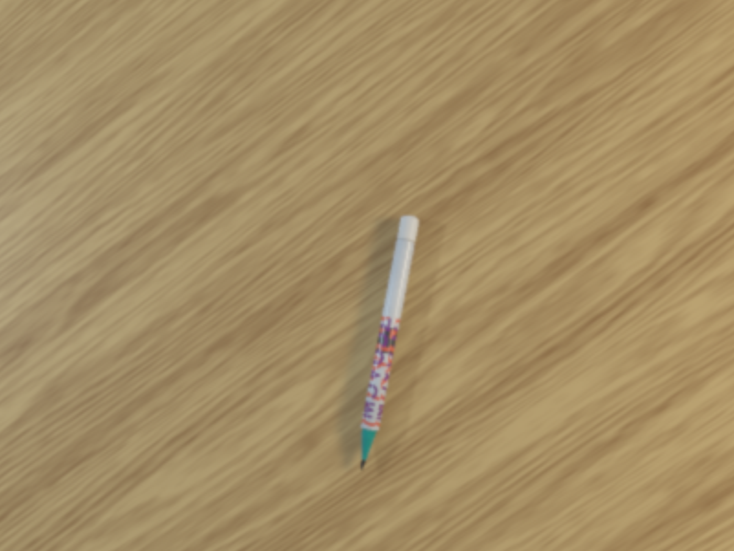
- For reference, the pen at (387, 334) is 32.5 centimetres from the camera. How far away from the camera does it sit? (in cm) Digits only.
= 32.5
